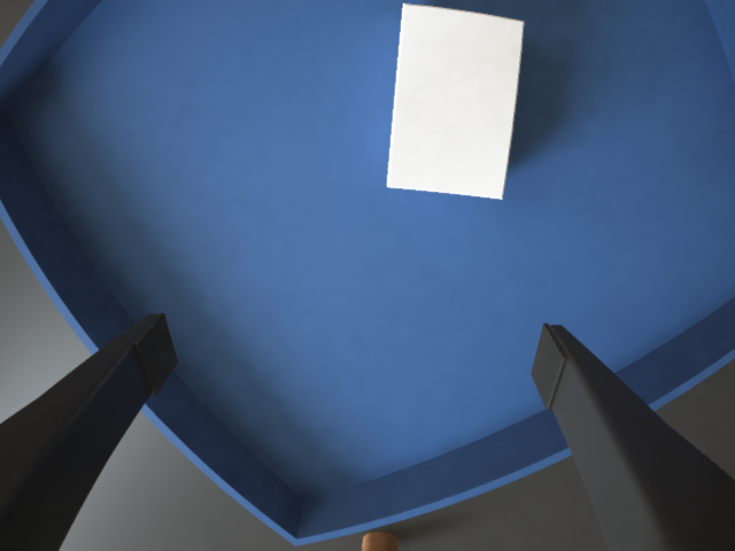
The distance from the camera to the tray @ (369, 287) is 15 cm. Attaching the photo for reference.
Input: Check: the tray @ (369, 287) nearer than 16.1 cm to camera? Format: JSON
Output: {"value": true}
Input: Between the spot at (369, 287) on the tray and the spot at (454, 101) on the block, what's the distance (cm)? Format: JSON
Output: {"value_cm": 7.4}
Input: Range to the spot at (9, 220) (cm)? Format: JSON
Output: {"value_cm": 11.9}
